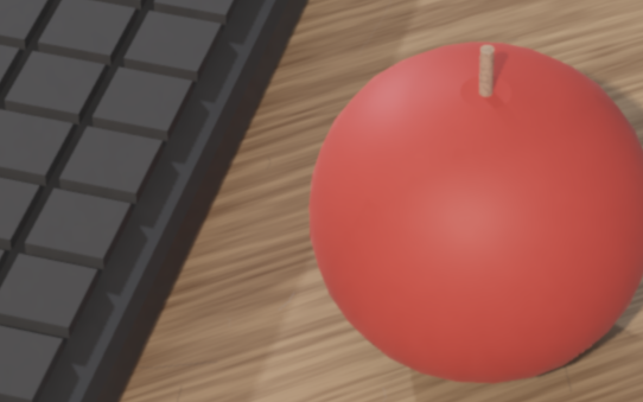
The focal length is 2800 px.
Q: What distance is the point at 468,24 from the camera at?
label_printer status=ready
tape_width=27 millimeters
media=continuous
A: 613 millimeters
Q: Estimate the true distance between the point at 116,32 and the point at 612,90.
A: 106 millimeters
